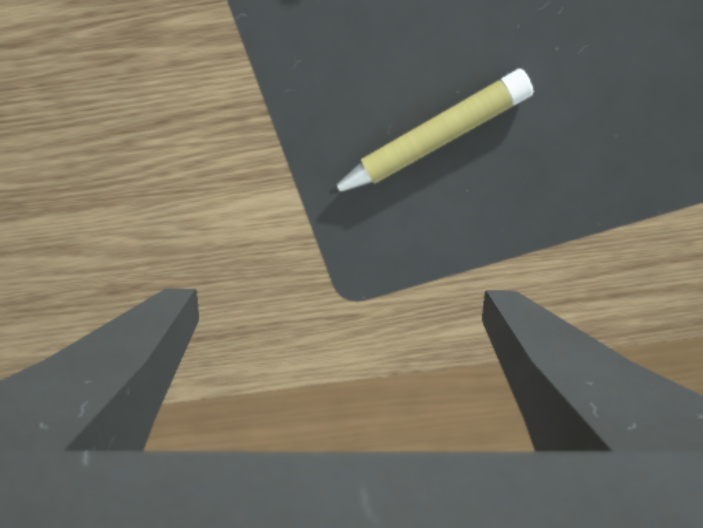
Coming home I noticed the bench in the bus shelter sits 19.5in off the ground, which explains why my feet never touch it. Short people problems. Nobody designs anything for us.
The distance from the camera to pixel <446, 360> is 16.6in.
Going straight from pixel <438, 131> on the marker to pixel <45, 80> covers 9.1in.
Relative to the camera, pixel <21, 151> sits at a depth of 13.8in.
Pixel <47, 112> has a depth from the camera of 13.4in.
